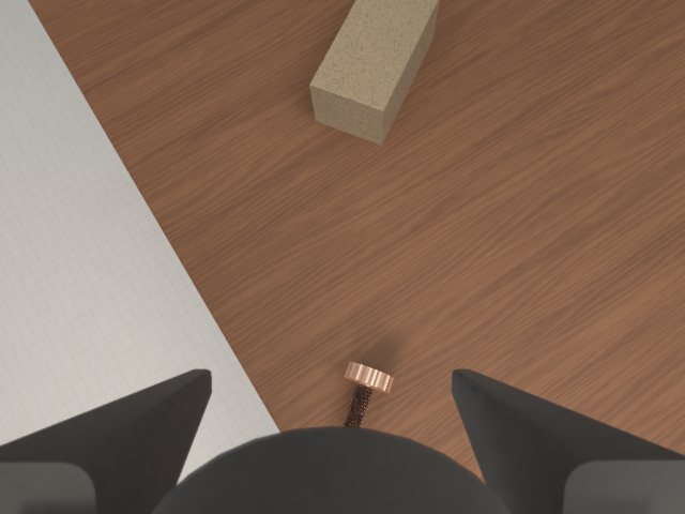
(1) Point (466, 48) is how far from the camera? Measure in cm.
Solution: 37.8cm
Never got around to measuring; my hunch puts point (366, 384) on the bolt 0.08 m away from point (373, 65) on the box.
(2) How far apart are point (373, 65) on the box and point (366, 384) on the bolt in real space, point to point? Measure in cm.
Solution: 19.9cm
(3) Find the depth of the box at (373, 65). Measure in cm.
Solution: 32.5cm
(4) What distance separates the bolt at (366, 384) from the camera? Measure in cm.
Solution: 28.6cm
